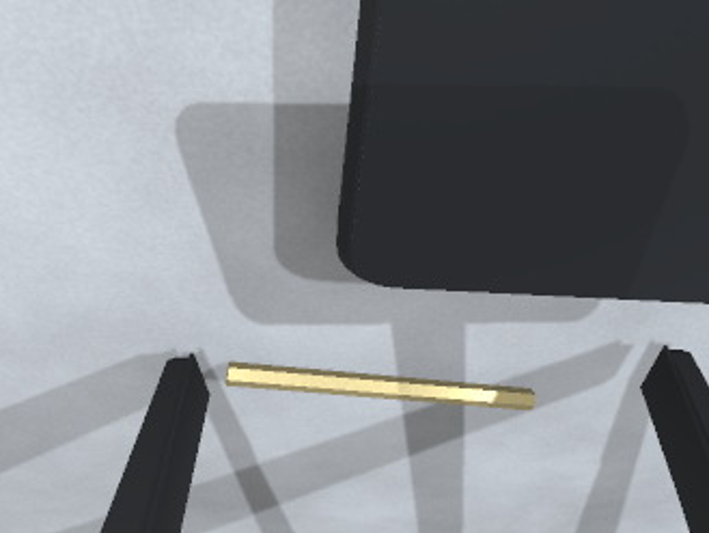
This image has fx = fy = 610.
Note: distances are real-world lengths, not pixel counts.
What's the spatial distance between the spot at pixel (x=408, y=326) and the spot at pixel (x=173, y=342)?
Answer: 46 millimeters
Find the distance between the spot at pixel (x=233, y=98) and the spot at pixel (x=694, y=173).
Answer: 62 millimeters
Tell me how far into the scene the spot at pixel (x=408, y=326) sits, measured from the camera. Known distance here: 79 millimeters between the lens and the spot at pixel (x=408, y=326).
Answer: 79 millimeters
